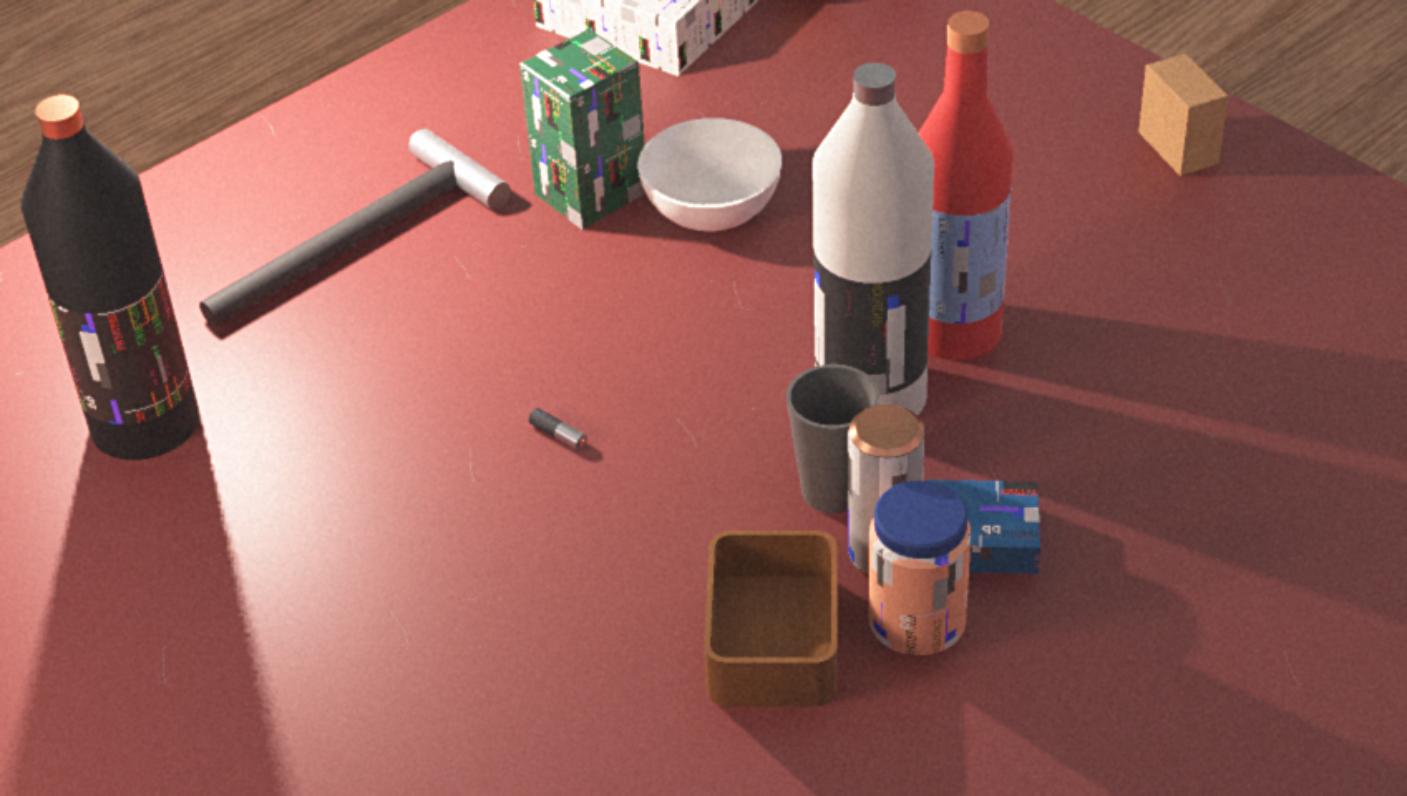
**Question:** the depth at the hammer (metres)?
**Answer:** About 2.05 m

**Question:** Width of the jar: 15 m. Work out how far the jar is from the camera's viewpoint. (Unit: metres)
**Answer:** About 1.64 m

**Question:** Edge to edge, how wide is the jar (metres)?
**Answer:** That 15 m doesn't fit this picture. I'd estimate 0.07 m.

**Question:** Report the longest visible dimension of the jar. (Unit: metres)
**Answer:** About 0.13 m

